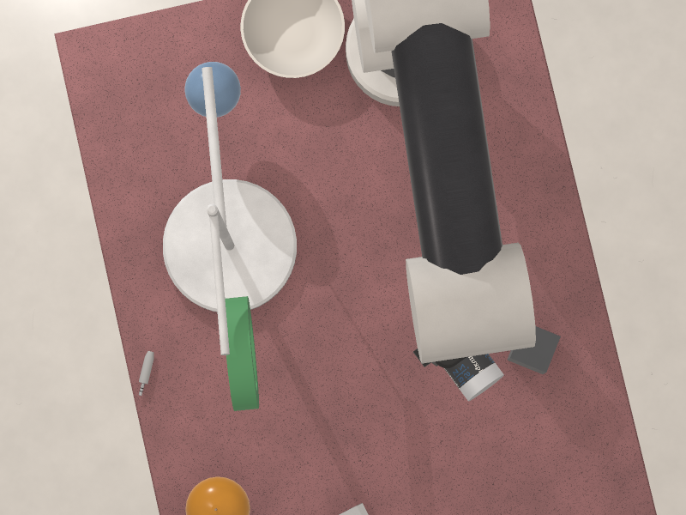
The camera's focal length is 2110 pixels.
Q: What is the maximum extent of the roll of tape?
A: Along its longest axis, the roll of tape measures 11 cm.
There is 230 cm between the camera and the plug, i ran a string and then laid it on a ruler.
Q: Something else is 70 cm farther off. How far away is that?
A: That would be 300 cm.
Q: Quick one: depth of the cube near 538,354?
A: The camera is separated from the cube near 538,354 by 227 cm.
